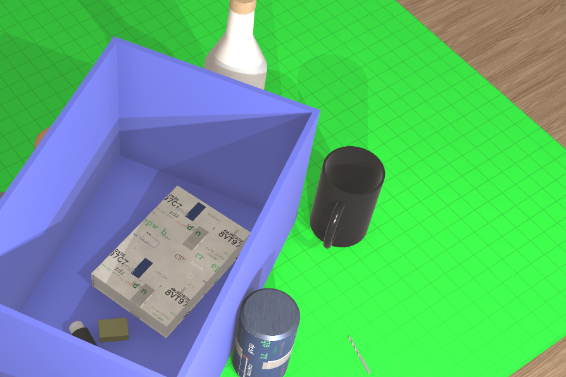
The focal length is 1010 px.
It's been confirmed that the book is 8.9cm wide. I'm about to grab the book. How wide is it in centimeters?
The book has a width of 8.9 centimeters.
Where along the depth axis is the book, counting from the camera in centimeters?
The range from the camera to the book is 90.8 centimeters.
